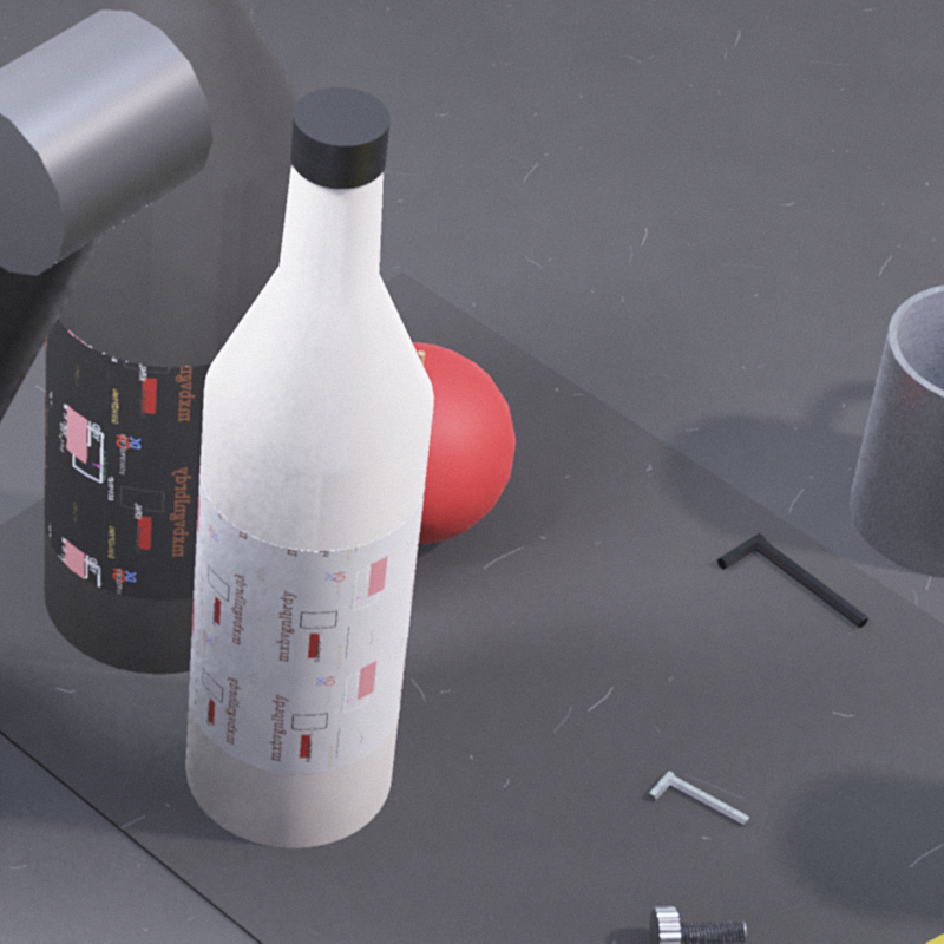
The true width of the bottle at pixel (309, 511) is 7.4 centimeters.
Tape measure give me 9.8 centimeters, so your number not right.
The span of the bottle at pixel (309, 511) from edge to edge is 9.8 centimeters.
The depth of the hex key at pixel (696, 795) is 165.5 centimeters.
